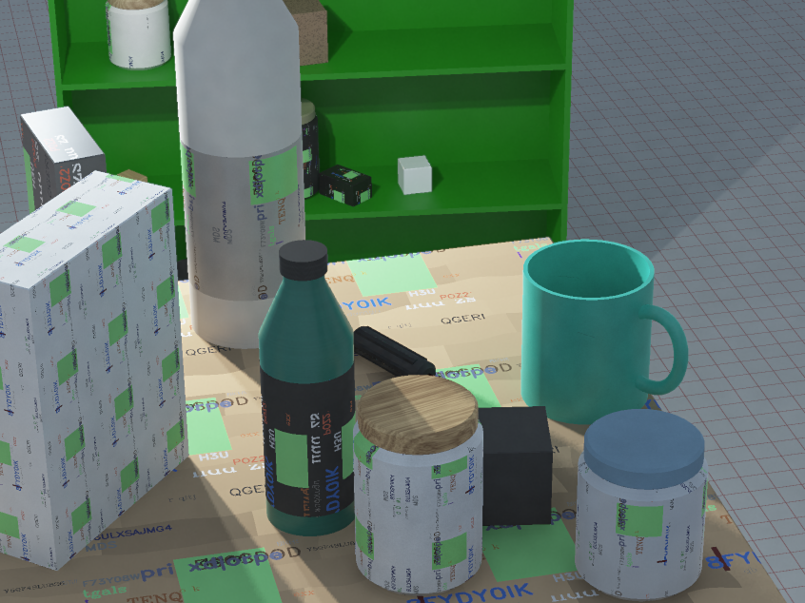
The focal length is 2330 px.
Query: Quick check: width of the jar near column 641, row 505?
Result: ~0.08 m.
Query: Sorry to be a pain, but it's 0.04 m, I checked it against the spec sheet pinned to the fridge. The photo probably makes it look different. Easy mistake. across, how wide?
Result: 0.04 m.
